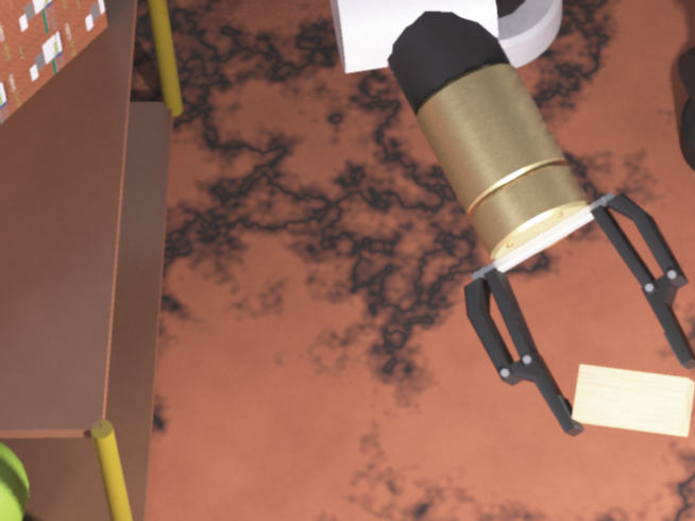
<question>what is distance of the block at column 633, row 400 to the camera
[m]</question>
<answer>1.85</answer>
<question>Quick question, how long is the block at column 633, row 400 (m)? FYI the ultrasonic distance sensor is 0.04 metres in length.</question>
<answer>0.07</answer>
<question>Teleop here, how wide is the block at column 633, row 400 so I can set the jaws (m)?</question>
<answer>0.03</answer>
